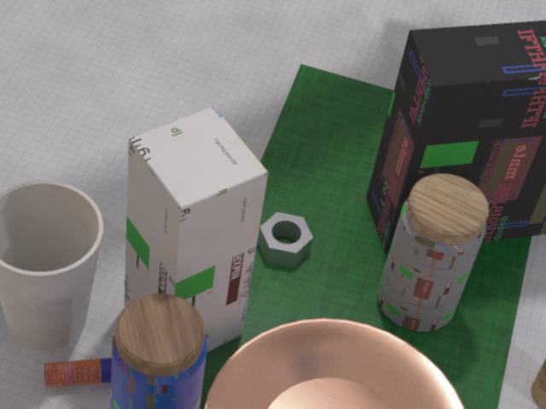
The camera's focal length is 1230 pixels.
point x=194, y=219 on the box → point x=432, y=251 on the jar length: 7.7 in
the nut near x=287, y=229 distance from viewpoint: 40.5 in
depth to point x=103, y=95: 44 in
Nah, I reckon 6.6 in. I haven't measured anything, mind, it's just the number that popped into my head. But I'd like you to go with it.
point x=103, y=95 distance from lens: 44 in
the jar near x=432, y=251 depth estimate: 35.5 in
